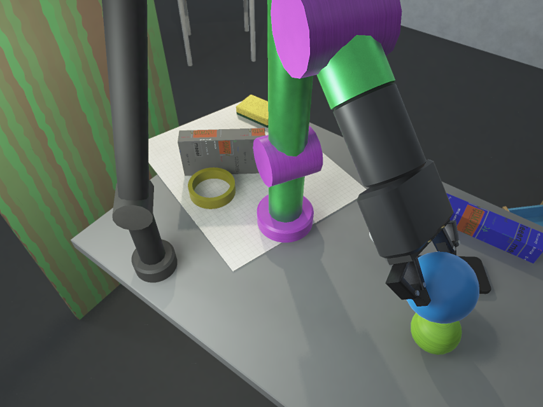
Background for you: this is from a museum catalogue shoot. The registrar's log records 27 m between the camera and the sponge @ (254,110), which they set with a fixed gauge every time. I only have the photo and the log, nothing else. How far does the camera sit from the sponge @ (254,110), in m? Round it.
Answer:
Roughly 1.01 m. The 27 m figure must have the wrong number or unit.
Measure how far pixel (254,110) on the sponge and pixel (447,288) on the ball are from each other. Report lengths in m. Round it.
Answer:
0.73 m.
